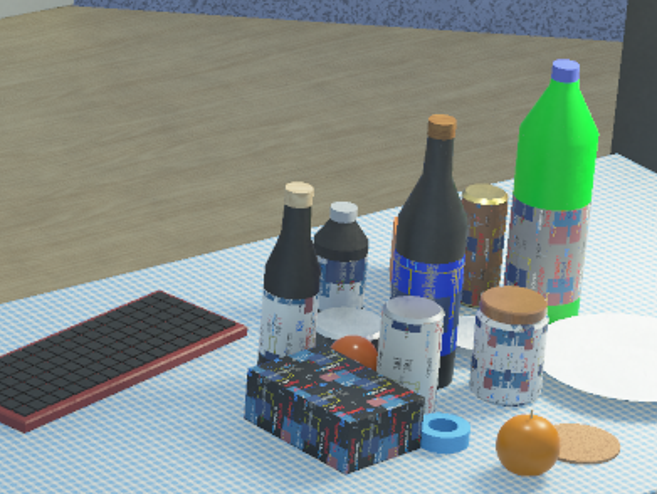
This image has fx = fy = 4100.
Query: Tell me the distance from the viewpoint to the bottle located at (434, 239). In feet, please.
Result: 14.3
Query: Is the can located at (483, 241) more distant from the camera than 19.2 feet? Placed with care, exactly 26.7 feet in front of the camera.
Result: yes
